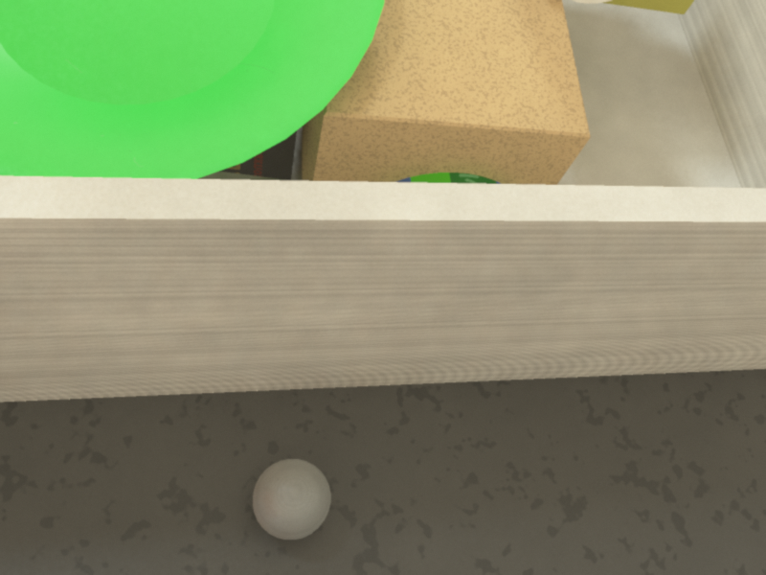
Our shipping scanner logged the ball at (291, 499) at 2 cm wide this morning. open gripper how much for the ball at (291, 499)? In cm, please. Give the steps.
Real size = 2.0 cm (from the question)
There's nothing to calculate: the width is 2.0 cm.
